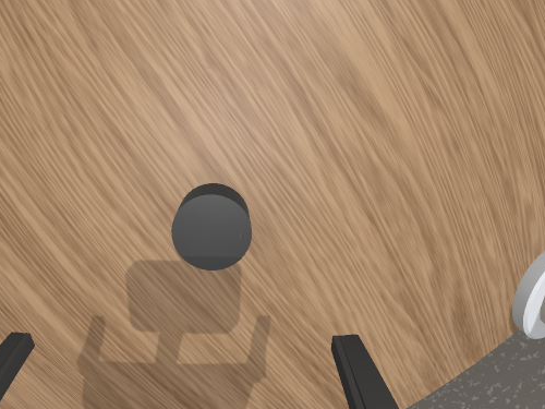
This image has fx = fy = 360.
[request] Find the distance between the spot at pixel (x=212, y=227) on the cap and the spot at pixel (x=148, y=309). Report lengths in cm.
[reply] 8.7 centimeters
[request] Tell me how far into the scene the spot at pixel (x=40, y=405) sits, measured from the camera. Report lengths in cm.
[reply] 24.2 centimeters
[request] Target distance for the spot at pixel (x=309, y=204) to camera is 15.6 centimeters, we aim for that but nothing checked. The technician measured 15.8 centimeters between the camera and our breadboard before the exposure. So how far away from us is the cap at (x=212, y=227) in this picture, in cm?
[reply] 18.7 centimeters
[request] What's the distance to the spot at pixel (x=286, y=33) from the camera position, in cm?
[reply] 18.9 centimeters
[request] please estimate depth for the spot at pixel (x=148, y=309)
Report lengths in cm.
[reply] 22.6 centimeters
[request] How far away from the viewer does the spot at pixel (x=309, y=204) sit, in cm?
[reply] 21.8 centimeters
